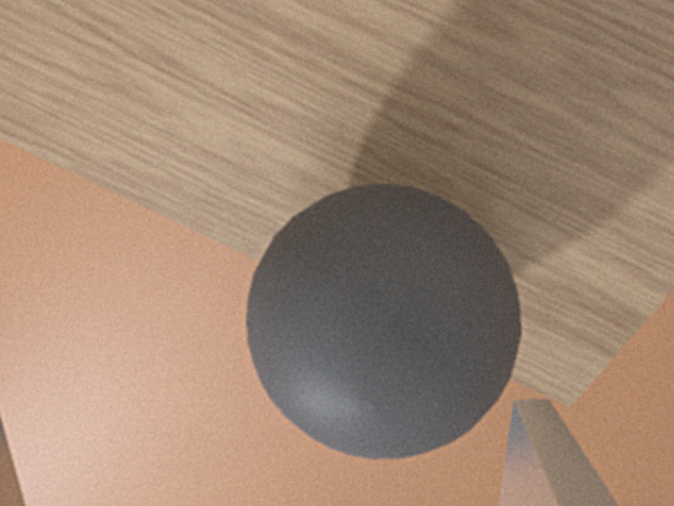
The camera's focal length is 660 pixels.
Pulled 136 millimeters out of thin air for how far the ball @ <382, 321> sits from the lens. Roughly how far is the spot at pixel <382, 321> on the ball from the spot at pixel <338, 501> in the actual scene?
About 138 millimeters.
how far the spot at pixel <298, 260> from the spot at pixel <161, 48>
Approximately 77 millimeters.
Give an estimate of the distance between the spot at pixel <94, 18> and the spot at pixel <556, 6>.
About 118 millimeters apart.
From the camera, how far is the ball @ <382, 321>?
The ball @ <382, 321> sits about 131 millimeters away.
